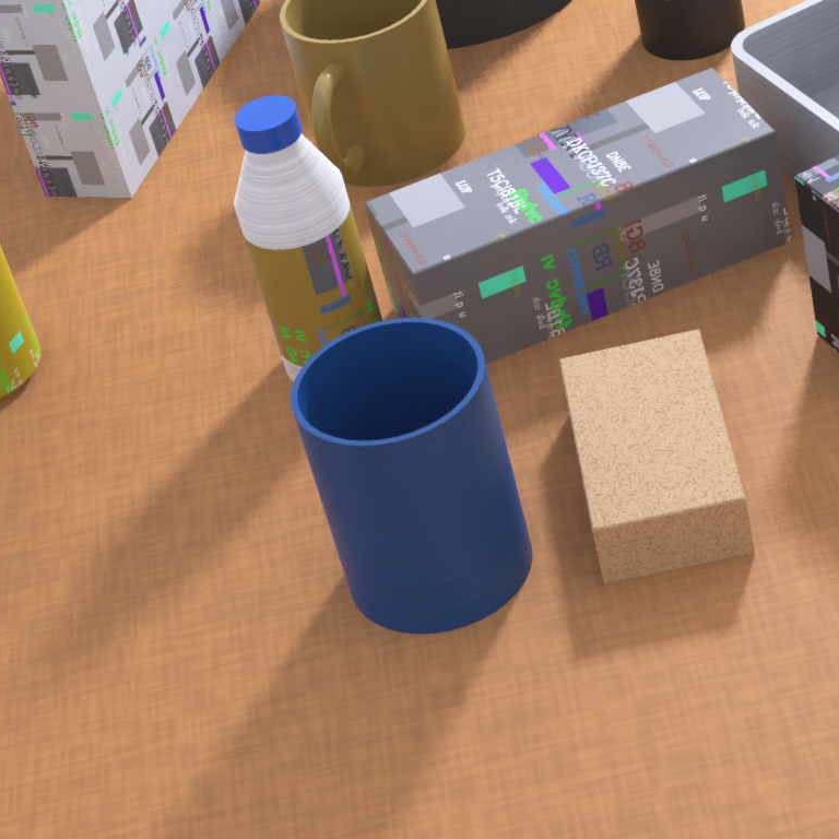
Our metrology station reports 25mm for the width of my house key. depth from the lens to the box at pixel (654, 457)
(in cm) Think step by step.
True size ≈ 6.7 cm
Opposite edges: (581, 471), (729, 440)
Apparent size = √((729 - 581)² + (471 - 440)²) = 151 px
Focal length ≈ 2490 px
Depth = focal length × true size / apparent size = 2490 × 6.7 / 151 = 110.5 cm
